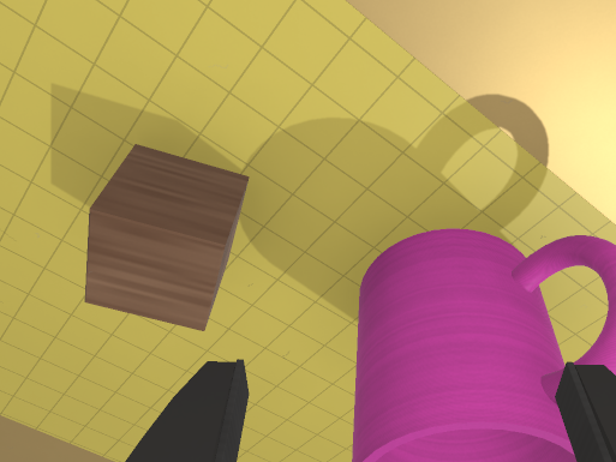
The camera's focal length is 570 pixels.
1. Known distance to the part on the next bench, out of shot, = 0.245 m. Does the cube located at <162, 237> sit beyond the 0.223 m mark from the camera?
no
